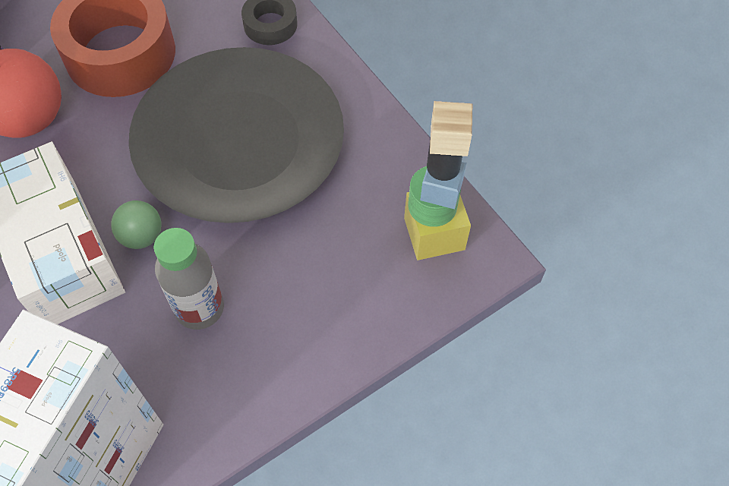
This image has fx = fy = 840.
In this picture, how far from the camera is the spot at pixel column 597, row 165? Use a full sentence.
Relative to the camera, the spot at pixel column 597, row 165 sits at a depth of 1.66 meters.

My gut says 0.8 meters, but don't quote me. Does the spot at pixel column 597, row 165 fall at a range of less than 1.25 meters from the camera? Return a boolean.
False

